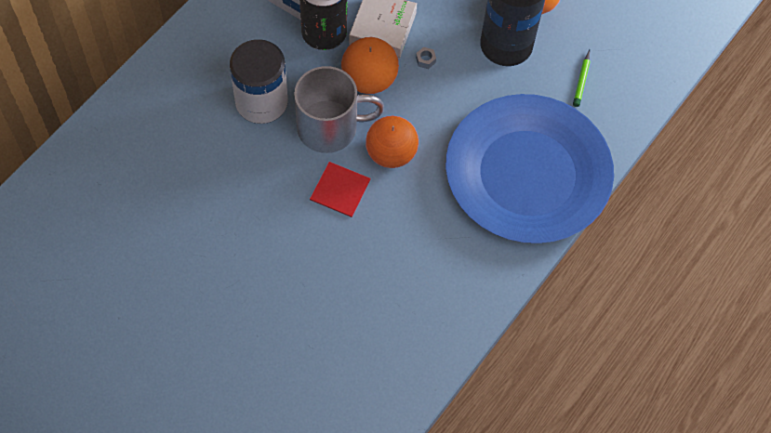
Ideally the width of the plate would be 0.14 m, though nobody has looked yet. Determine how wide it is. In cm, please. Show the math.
Depth: about 168.8 cm
Endpoints: (446, 168), (613, 168)
Apparent size = 613 - 446 = 167 px
Focal length: about 1260 px
True size = depth * apparent size / focal length = 168.8 * 167 / 1260 = 22.4 cm
